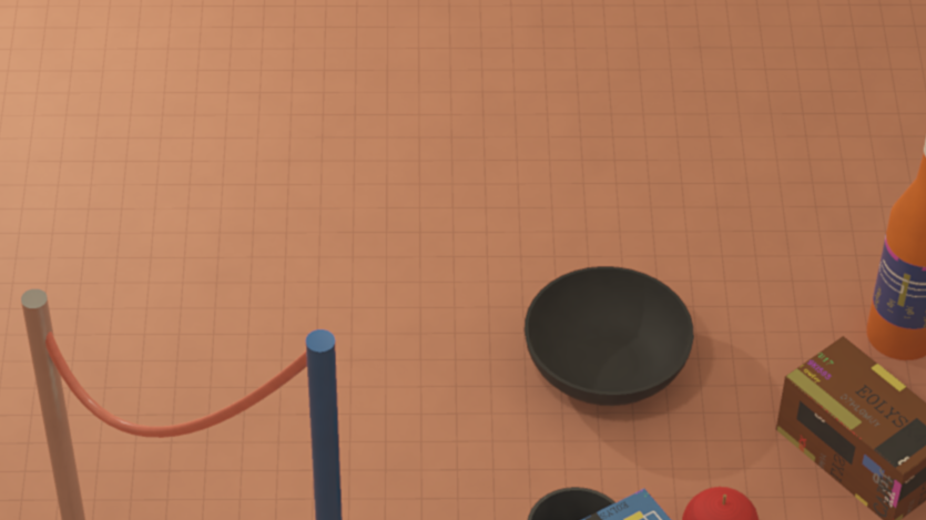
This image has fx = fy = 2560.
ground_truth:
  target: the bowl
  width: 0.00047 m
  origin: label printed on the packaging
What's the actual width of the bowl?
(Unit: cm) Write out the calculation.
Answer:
0.00047 m can't be right, so I'll go by the picture.
Distance from the camera ≈ 209.3 cm
Opposite edges: (525, 335), (693, 335)
Size in pixels = 693 - 525 = 168 px
Real size = distance from the camera × size in pixels / focal length = 209.3 × 168 / 2560 = 13.7 cm
